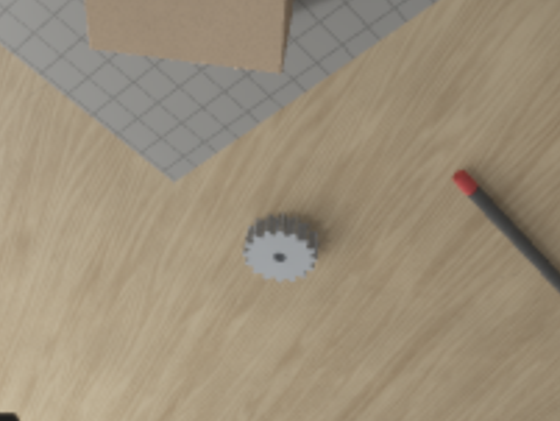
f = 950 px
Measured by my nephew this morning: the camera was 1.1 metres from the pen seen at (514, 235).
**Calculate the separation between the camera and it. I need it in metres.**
1.1 metres.

